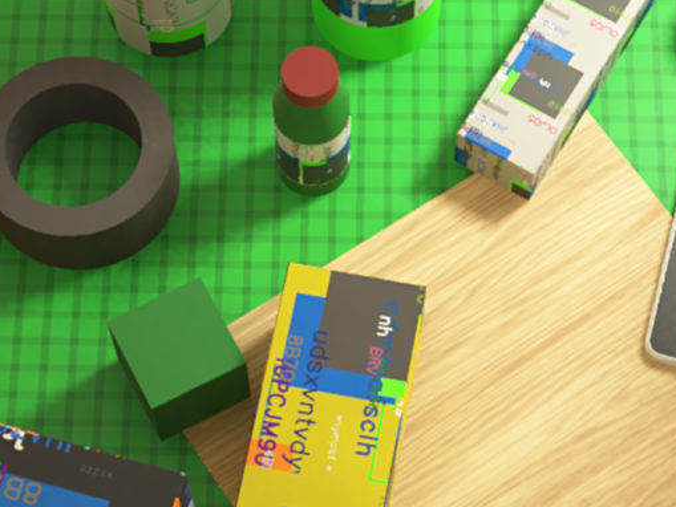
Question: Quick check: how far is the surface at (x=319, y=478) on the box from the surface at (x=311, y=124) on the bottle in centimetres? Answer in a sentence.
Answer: The Euclidean distance from the surface at (x=319, y=478) on the box to the surface at (x=311, y=124) on the bottle measures 19.5 cm.

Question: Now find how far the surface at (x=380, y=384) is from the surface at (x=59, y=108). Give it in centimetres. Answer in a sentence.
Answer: In the real scene, the surface at (x=59, y=108) and the surface at (x=380, y=384) are separated by 26.6 cm, point to point.

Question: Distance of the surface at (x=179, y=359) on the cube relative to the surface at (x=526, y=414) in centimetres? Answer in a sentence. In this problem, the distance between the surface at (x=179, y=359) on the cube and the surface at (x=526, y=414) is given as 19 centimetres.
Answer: The Euclidean distance from the surface at (x=179, y=359) on the cube to the surface at (x=526, y=414) measures 19 cm.

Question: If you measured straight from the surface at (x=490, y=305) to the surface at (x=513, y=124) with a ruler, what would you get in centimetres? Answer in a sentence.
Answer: The vector from the surface at (x=490, y=305) to the surface at (x=513, y=124) has a length of 10.1 cm.

